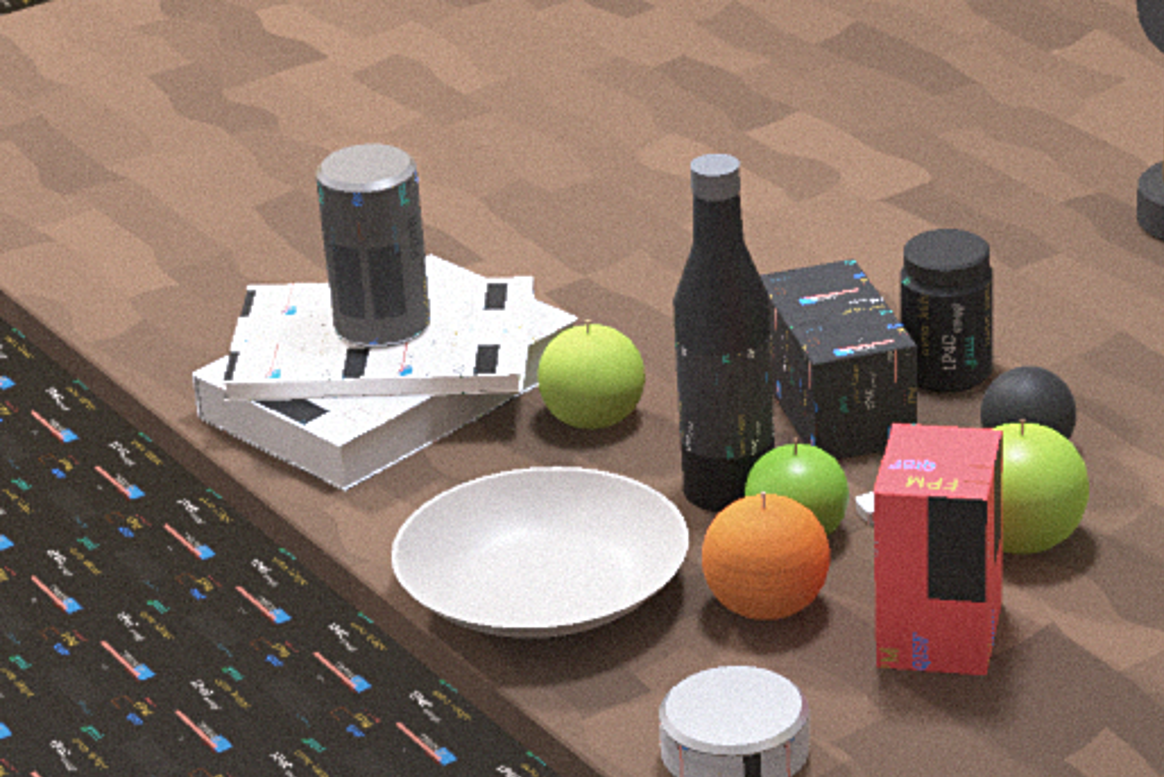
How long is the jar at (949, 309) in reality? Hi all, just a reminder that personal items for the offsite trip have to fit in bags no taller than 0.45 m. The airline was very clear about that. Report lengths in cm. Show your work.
Depth: about 222.4 cm
Opposite edges: (946, 229), (946, 393)
Size in pixels = 393 - 229 = 164 px
Focal length: about 3330 px
True size = depth * size in pixels / focal length = 222.4 * 164 / 3330 = 11.0 cm
